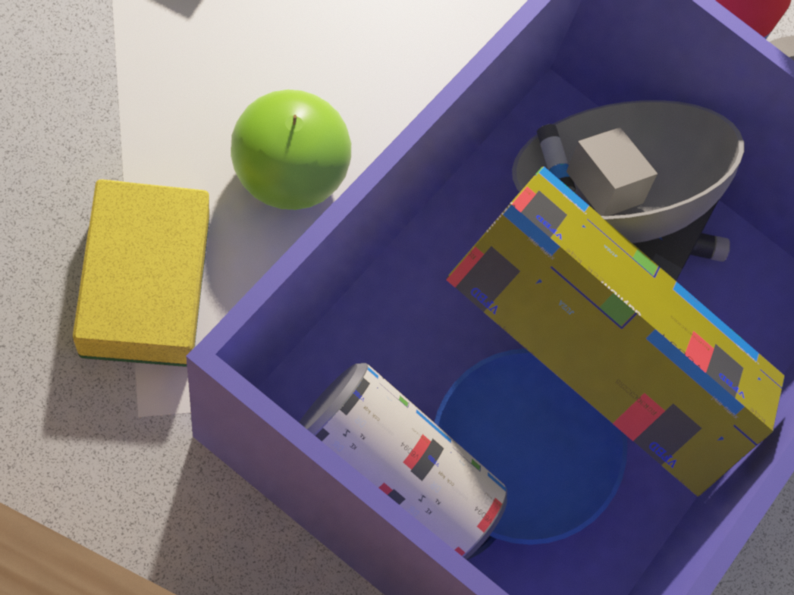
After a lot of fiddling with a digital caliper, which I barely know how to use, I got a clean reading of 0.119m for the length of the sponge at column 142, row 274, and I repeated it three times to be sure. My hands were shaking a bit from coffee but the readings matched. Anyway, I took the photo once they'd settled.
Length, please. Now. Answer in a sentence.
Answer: The overall length of the sponge at column 142, row 274 works out to 0.119m.
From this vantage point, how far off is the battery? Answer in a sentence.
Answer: Relative to the camera, the battery sits at a depth of 0.892m.
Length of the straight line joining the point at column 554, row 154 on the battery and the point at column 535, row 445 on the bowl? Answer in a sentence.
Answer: The vector from the point at column 554, row 154 on the battery to the point at column 535, row 445 on the bowl has a length of 0.199m.
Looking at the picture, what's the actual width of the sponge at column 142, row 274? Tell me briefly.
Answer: The width of the sponge at column 142, row 274 is 0.076m.
